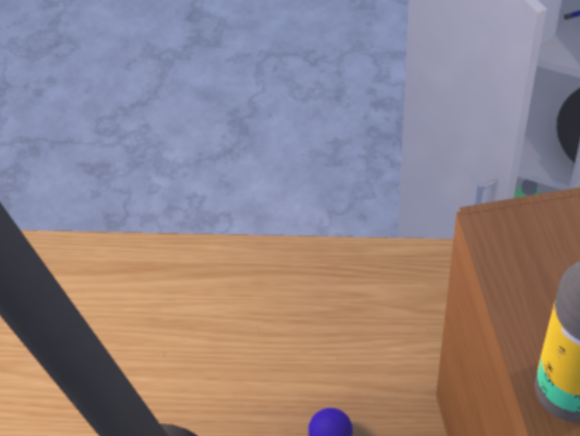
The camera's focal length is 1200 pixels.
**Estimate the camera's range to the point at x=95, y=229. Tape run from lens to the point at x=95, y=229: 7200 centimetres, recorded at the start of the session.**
About 237 centimetres, going by the photo. Is 7200 centimetres a typo?

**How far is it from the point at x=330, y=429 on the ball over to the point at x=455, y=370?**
14 centimetres

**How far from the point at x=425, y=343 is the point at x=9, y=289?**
57 centimetres

